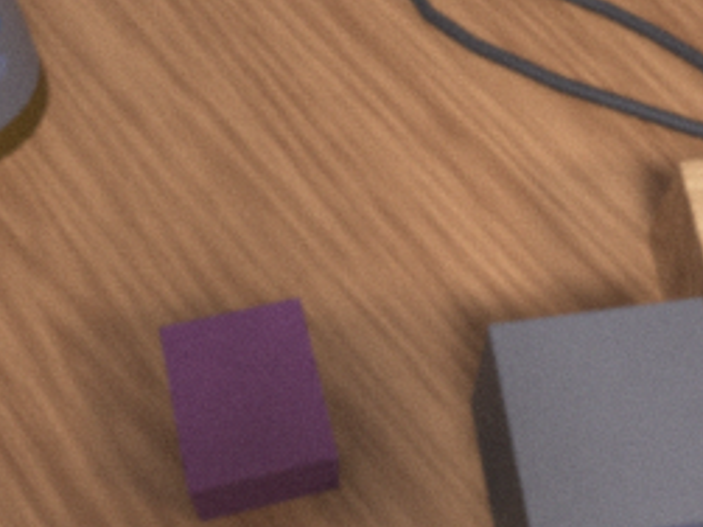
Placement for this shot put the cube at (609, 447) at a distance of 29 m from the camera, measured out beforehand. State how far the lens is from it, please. I think there's been a mix-up: it looks like 28.8 cm, not 29 m.
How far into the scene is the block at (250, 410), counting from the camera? 32.4 cm.
